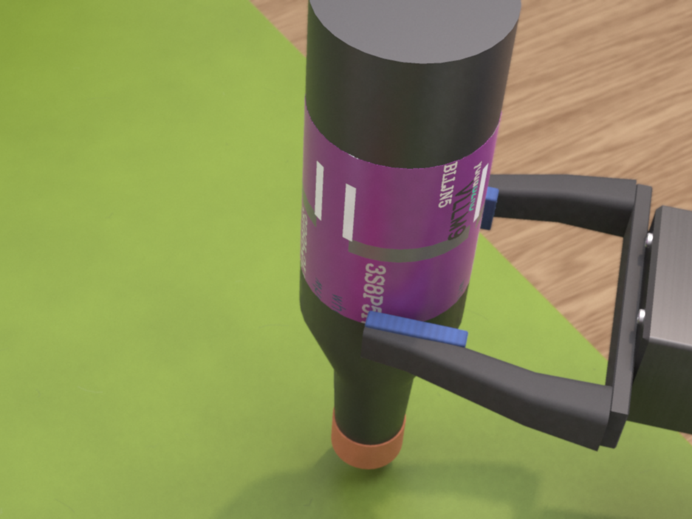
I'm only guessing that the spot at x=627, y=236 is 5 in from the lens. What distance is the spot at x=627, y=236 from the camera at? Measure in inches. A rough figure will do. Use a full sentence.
The camera sees the spot at x=627, y=236 at a depth of 18 in.

